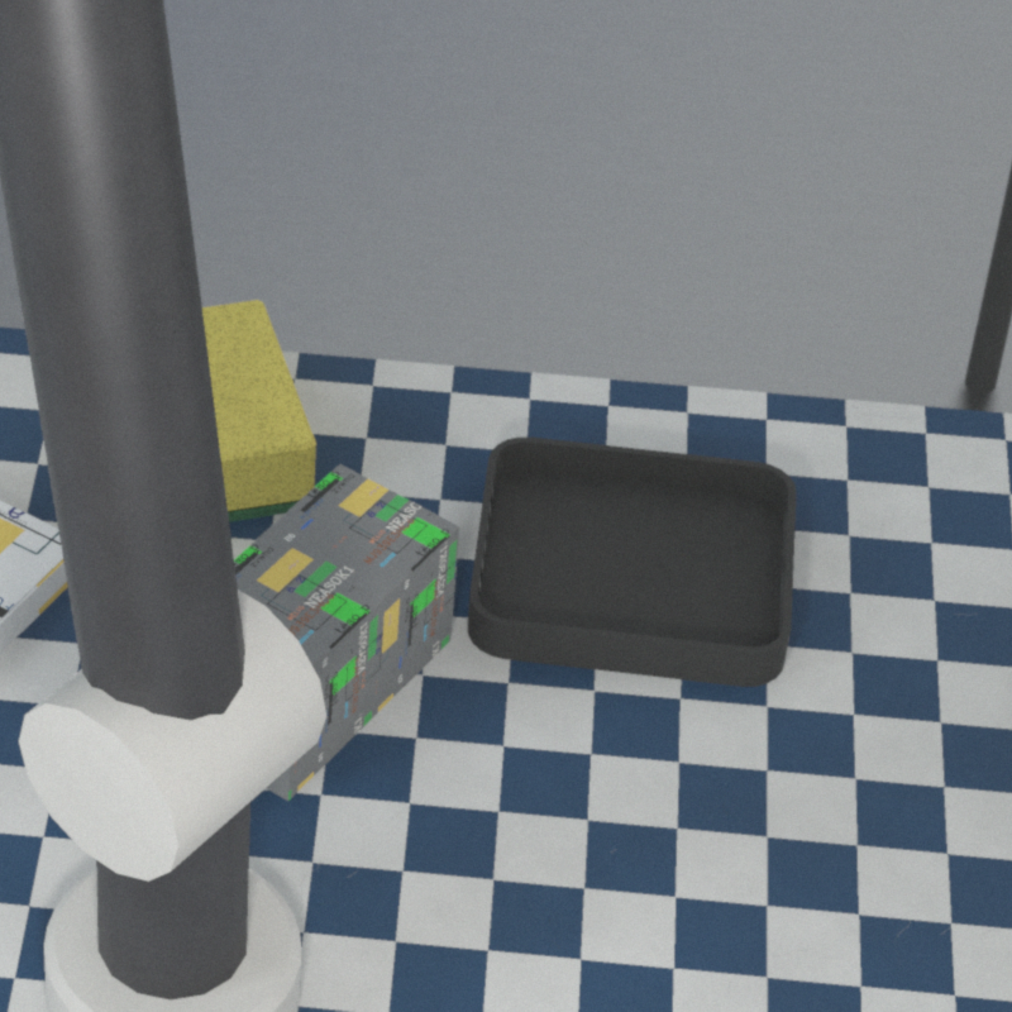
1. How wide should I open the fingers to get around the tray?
0.14 m
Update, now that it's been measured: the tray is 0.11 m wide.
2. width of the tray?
0.11 m
